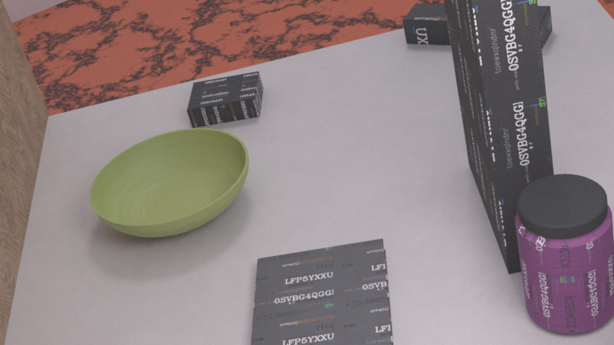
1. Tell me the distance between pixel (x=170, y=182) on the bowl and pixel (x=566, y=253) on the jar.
roughly 53.2 cm
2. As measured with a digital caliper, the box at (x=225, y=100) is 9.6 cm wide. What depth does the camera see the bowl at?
roughly 119.7 cm
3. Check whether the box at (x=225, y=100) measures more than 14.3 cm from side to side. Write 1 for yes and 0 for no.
0
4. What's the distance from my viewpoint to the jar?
roughly 81.9 cm
